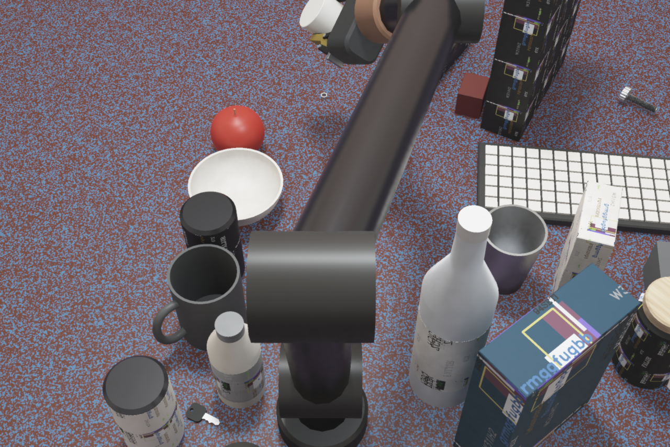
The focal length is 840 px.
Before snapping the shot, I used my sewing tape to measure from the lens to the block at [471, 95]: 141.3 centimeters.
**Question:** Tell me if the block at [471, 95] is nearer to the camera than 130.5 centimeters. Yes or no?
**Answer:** No.

